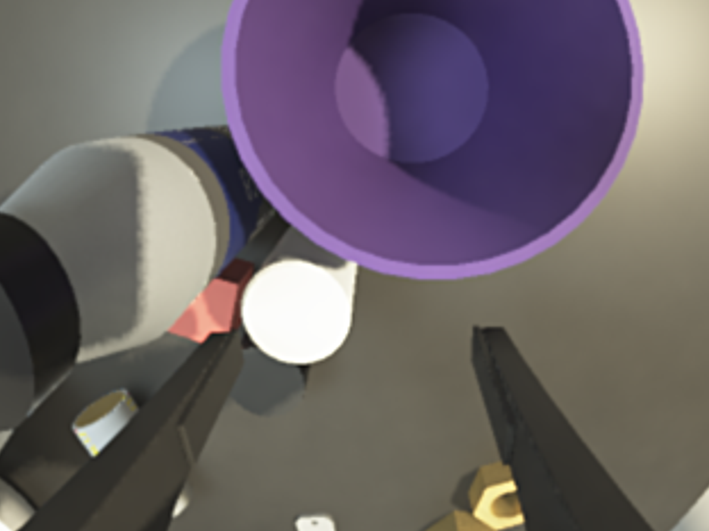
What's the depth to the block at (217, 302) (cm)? 17.7
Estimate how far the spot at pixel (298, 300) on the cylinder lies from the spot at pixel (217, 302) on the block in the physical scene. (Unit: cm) 5.7
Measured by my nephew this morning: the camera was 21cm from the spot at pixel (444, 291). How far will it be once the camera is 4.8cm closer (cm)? 16.2
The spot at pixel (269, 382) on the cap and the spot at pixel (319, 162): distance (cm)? 9.6
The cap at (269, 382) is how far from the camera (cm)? 19.1
